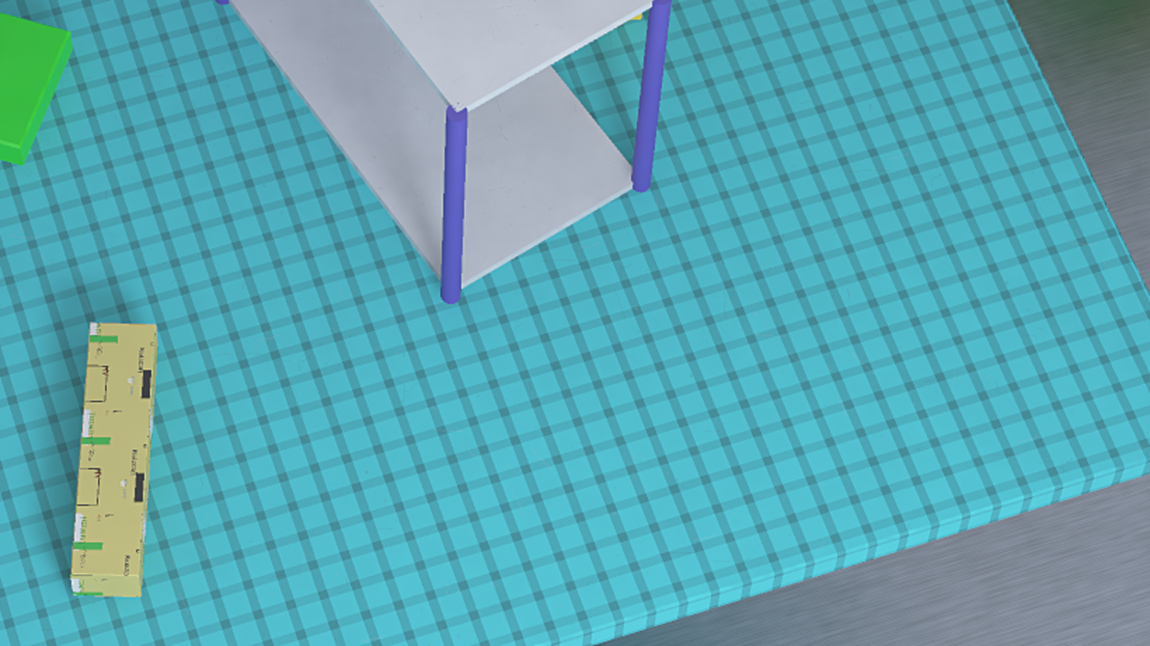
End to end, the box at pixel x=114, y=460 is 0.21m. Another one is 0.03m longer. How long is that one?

That comes to 0.24m.

